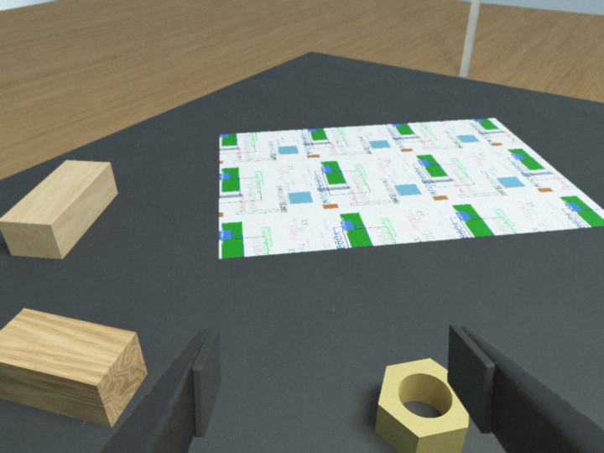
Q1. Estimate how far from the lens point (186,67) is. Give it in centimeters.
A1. 275.9 centimeters

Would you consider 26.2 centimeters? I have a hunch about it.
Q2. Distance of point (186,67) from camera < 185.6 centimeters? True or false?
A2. false

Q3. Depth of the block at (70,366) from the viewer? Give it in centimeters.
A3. 23 centimeters

